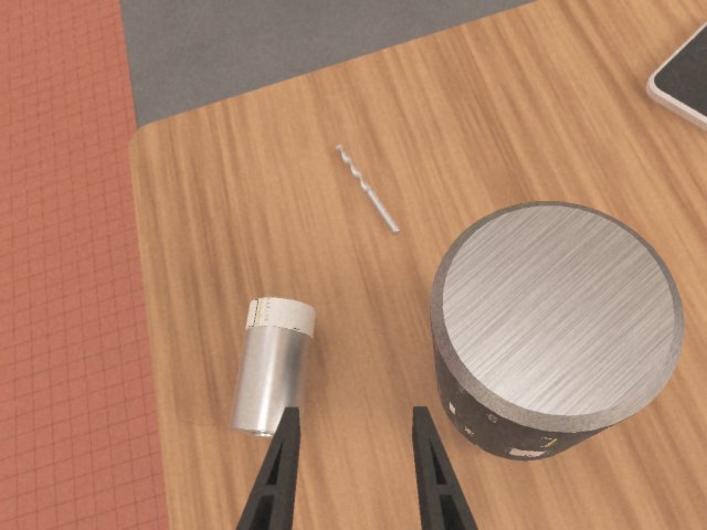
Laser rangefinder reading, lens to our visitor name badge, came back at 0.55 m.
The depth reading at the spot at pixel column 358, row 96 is 0.351 m.
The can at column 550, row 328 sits 0.168 m from the camera.
